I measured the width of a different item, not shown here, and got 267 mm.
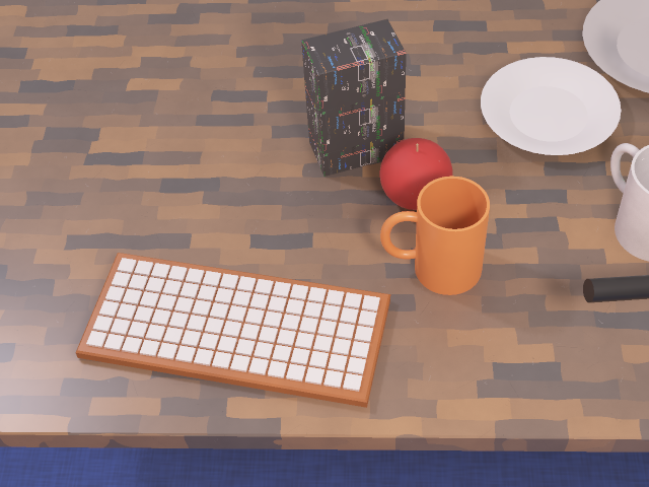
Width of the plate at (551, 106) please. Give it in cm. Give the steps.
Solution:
Distance ≈ 125.4 cm
Endpoints: (481, 106), (620, 106)
Apparent size = 620 - 481 = 139 px
Focal length ≈ 1060 px
Real size = distance × apparent size / focal length = 125.4 × 139 / 1060 = 16.4 cm
